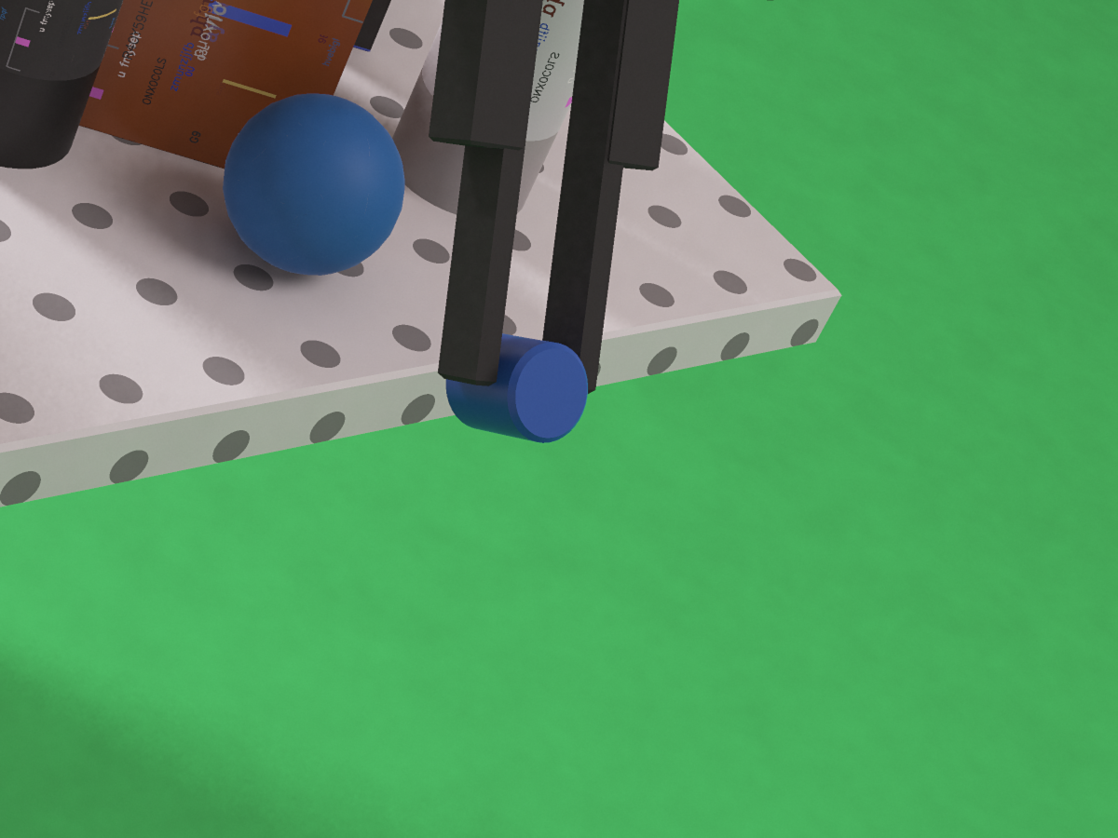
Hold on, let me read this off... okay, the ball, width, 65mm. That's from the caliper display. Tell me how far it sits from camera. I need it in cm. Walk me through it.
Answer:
True span = 6.5 cm (as stated)
Opposite edges: (223, 184), (403, 184)
Span in the image = 403 − 223 = 180 px
Focal length ≈ 2890 px
Depth = focal length × true span / span in the image = 2890 × 6.5 / 180 = 104.4 cm
